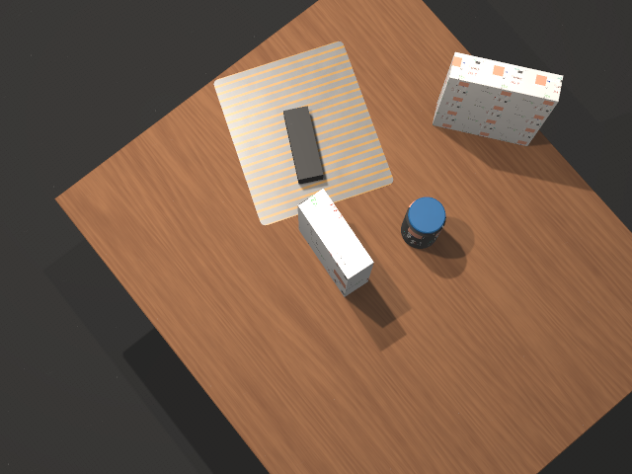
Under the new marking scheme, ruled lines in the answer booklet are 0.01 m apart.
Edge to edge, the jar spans 0.08 m.
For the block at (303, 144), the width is 0.05 m.
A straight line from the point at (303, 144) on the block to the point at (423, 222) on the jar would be 0.33 m long.
